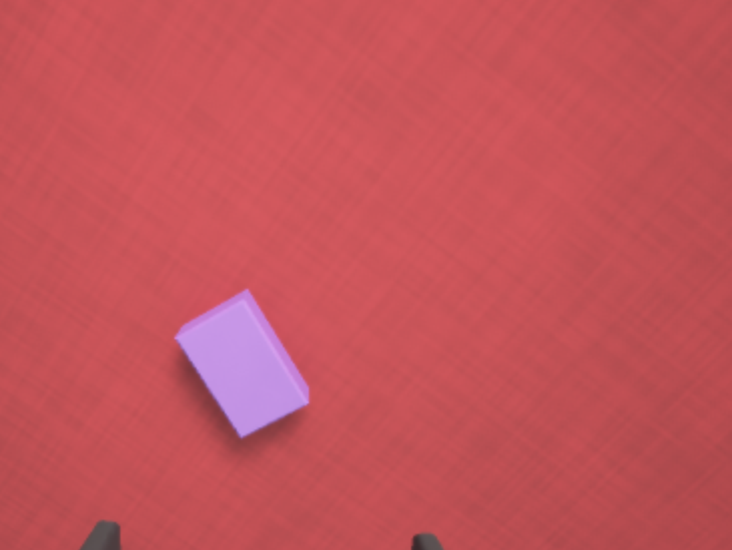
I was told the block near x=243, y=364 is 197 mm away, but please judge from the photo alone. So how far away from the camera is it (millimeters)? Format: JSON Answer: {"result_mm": 149}
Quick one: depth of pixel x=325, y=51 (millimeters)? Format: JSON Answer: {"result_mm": 146}
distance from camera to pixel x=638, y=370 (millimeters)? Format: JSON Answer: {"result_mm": 179}
